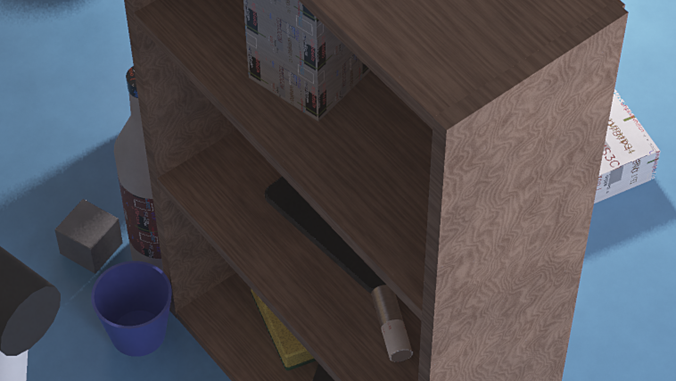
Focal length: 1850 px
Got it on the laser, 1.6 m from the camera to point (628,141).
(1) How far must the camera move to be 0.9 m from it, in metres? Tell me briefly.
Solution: That would be 0.7 m.
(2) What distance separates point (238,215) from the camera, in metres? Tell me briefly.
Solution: Point (238,215) has a depth from the camera of 1.37 m.
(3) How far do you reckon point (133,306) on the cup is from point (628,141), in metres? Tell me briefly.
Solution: A straight line from point (133,306) on the cup to point (628,141) would be 0.45 m long.
